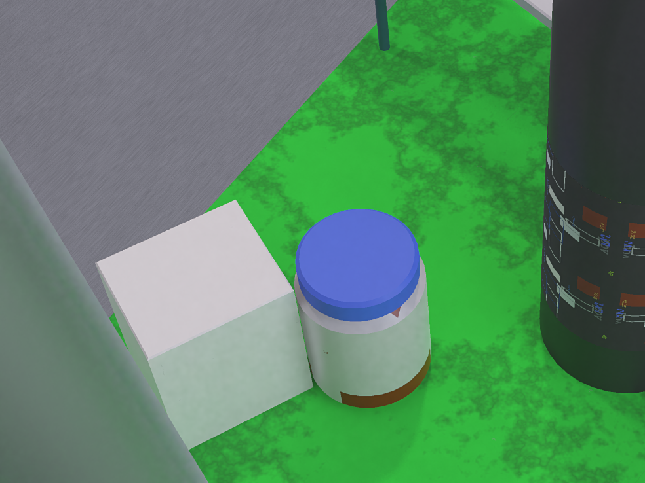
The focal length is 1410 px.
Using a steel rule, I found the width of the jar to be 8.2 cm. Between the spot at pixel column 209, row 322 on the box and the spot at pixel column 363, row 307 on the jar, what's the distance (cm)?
9.5

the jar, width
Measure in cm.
8.2

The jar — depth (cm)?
86.5

